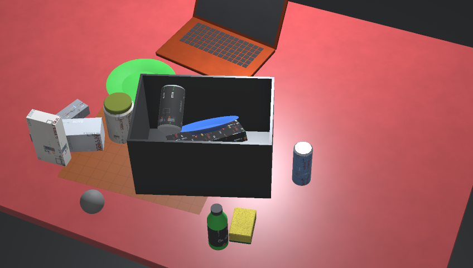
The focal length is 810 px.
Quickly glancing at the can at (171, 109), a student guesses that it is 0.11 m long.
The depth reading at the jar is 2.33 m.
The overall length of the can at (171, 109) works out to 0.13 m.
